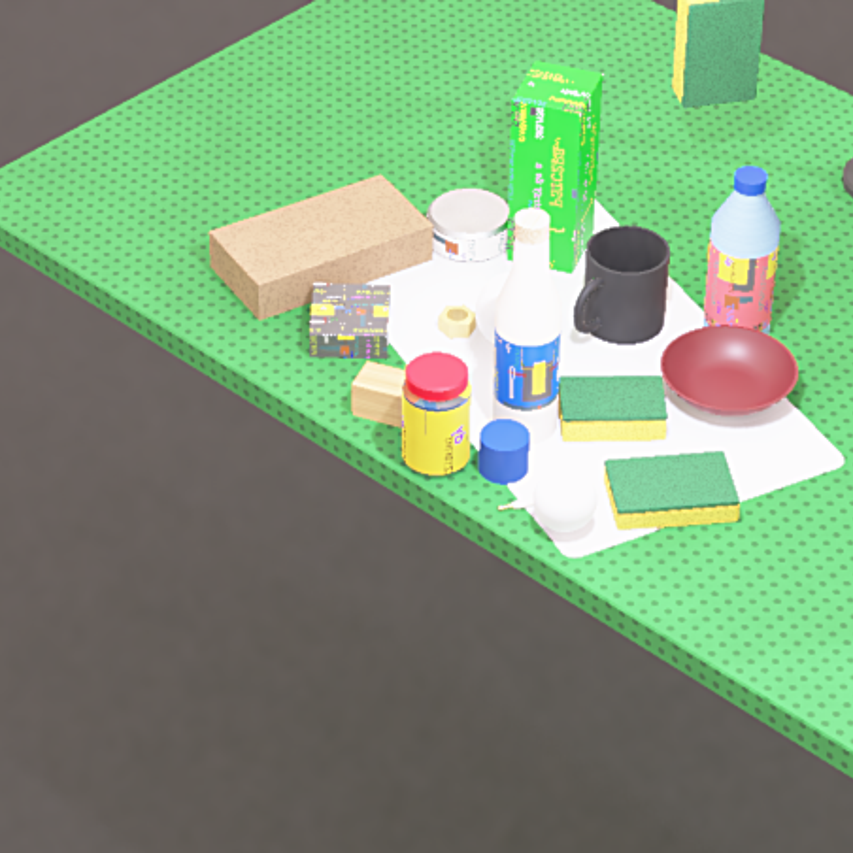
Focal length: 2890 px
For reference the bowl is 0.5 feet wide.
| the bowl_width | 0.5 feet |
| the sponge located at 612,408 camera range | 10.4 feet |
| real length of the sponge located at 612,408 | 0.4 feet |
